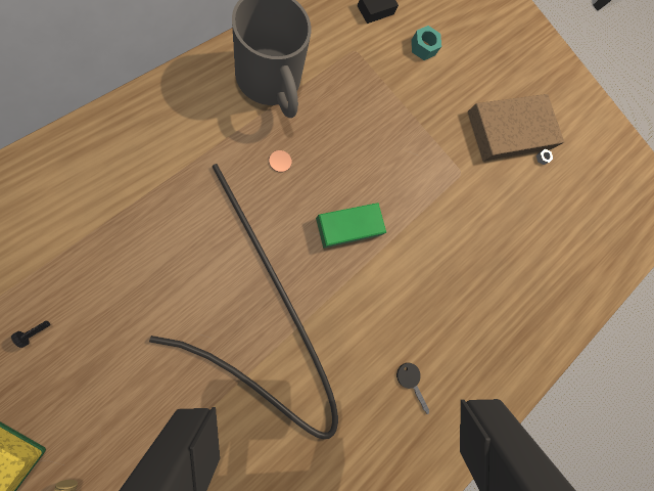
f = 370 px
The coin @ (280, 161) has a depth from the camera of 15.7 inches.
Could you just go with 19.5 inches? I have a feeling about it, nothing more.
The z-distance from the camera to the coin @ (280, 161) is 15.7 inches.
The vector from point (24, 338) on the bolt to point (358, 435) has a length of 12.5 inches.
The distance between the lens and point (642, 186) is 19.8 inches.
